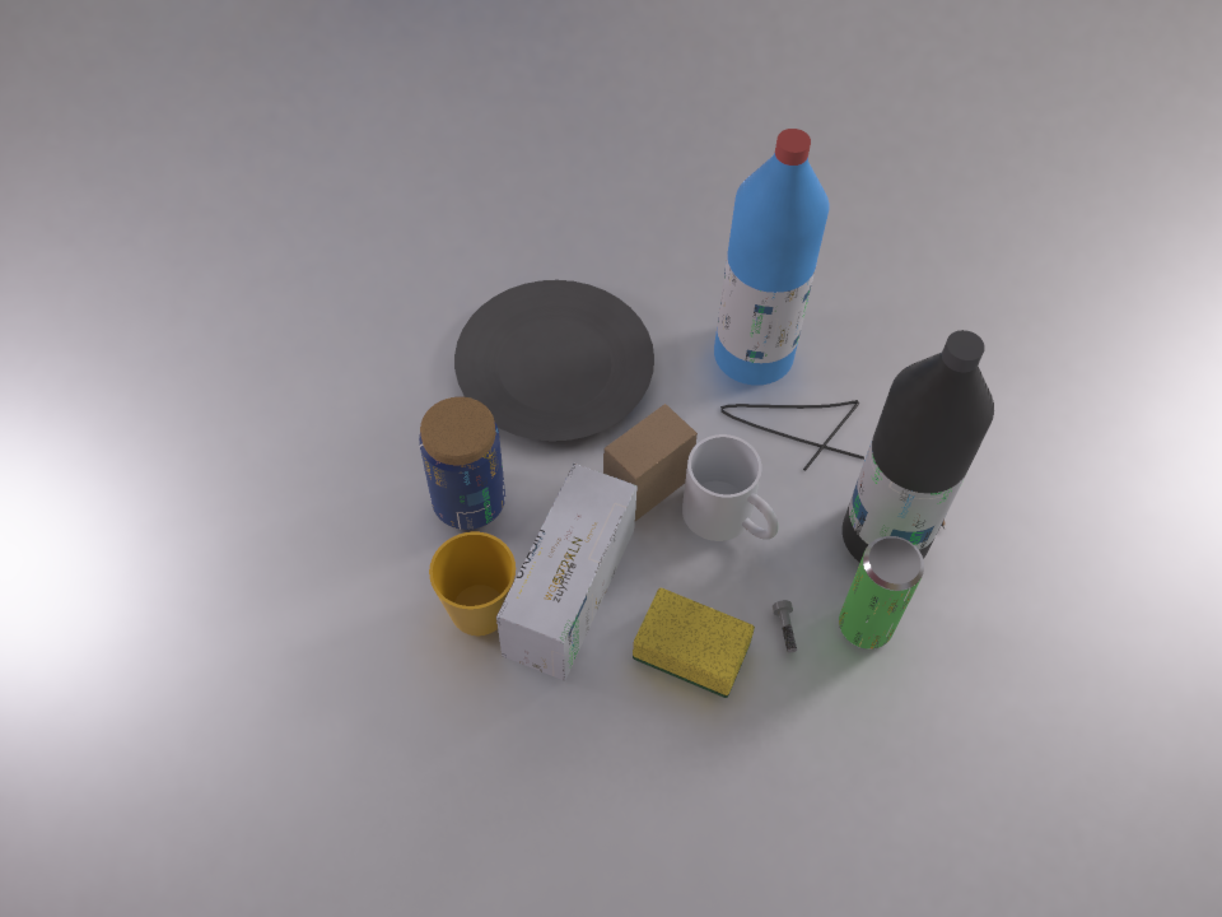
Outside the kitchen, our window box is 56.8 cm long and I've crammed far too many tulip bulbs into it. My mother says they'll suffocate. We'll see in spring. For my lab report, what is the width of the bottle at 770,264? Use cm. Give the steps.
Distance ≈ 120.5 cm
Edge pixels: (729, 250), (816, 262)
Size in the image = √((816 − 729)² + (262 − 250)²) = 88 px
Focal length ≈ 1260 px
True size = distance × size in the image ÷ focal length = 120.5 × 88 ÷ 1260 = 8.4 cm
